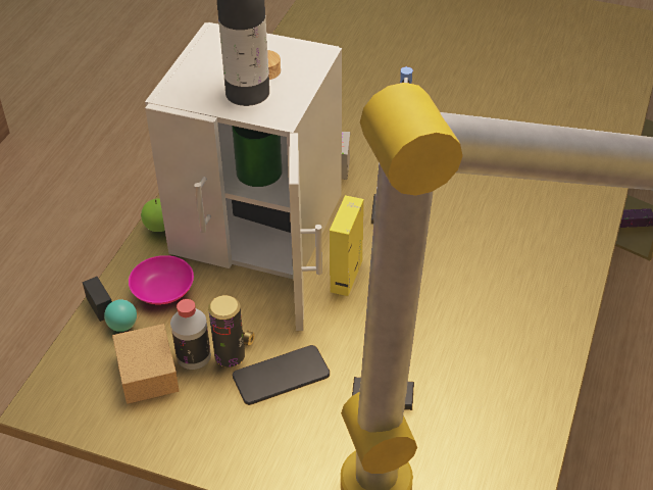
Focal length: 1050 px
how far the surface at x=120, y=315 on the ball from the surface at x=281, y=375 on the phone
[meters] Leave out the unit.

0.3

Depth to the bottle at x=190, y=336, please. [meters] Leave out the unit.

1.76

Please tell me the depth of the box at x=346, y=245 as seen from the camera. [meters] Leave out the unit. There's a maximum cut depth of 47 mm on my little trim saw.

1.84

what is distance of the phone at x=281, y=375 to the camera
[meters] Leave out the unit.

1.8

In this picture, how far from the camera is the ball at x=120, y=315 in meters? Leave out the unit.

1.84

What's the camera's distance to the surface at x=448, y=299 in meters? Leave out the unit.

1.93

